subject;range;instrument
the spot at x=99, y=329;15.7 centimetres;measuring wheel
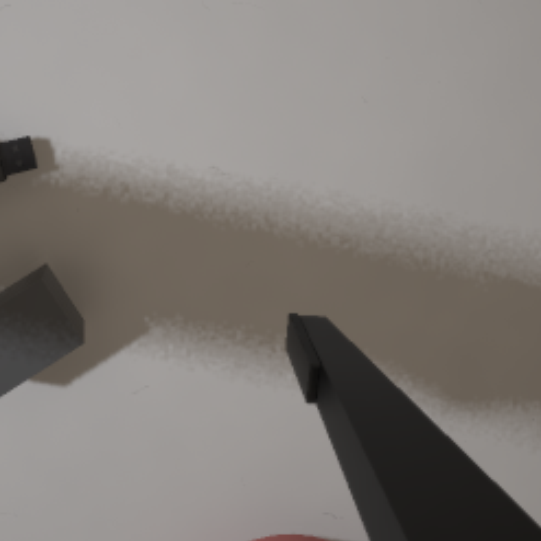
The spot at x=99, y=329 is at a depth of 15.7 centimetres.
